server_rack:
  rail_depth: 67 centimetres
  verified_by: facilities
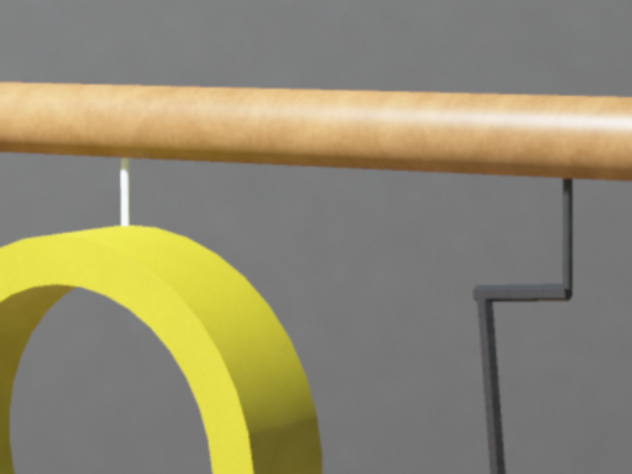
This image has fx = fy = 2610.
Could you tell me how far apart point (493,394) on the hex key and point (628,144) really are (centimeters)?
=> About 6 centimetres.
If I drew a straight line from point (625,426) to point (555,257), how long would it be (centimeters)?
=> About 27 centimetres.
